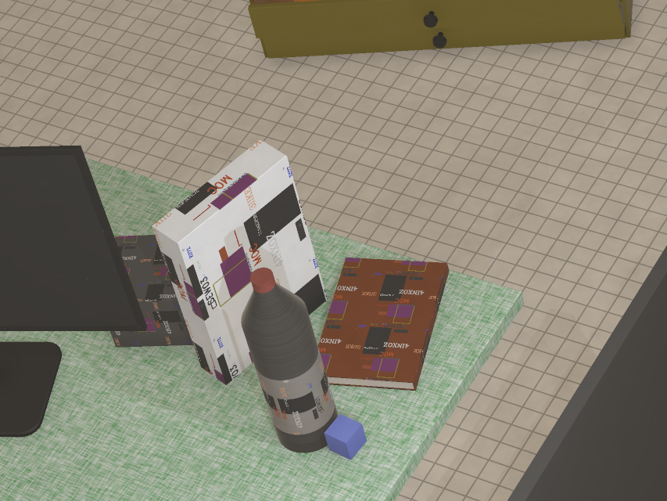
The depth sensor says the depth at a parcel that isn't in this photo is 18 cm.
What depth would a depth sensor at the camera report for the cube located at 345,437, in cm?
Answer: Roughly 332 cm
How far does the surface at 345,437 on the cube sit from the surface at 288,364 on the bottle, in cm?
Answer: Roughly 16 cm
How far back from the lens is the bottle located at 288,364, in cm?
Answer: Roughly 323 cm
